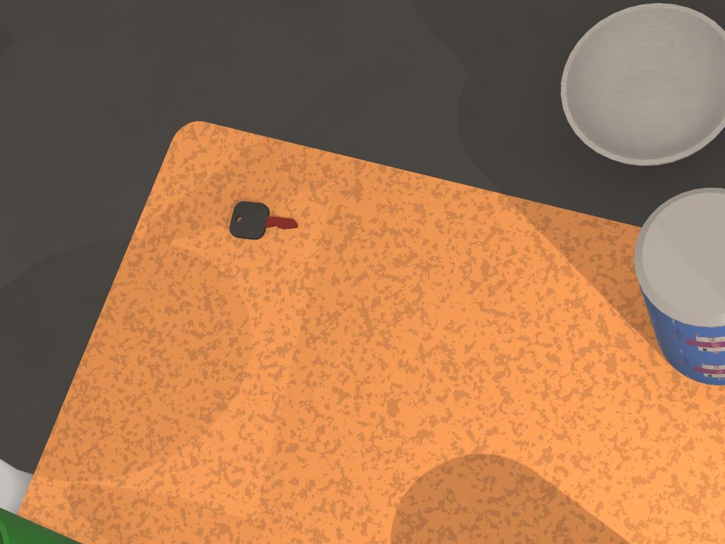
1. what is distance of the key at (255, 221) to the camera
780 mm
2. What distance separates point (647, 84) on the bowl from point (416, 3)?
158 mm
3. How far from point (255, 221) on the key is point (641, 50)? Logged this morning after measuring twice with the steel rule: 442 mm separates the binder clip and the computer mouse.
250 mm
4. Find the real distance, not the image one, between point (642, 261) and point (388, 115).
248 mm
